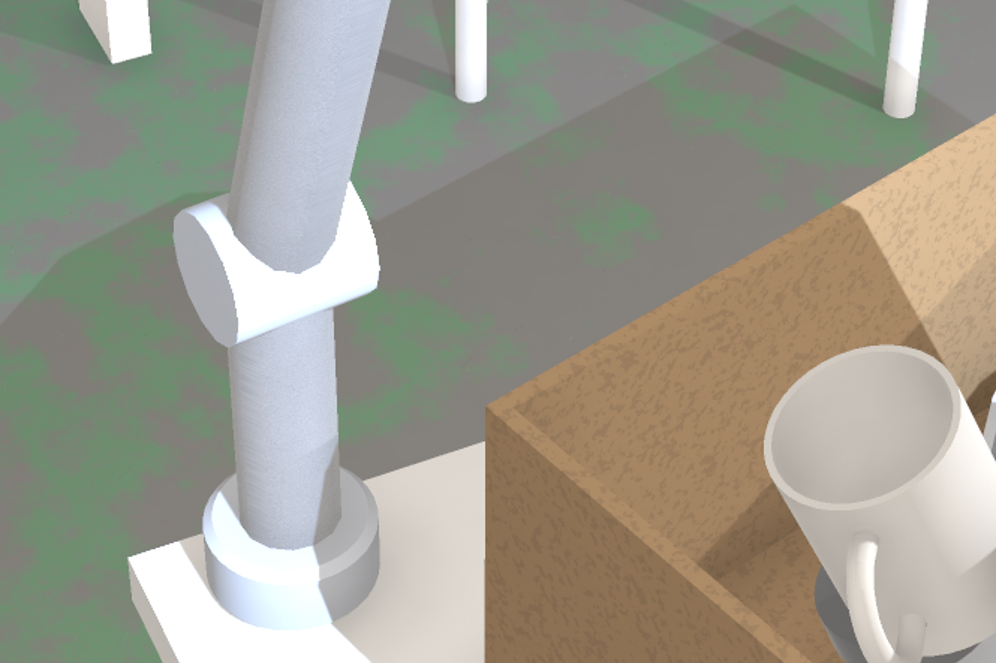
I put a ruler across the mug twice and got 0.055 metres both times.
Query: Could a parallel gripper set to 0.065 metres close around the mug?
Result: Yes
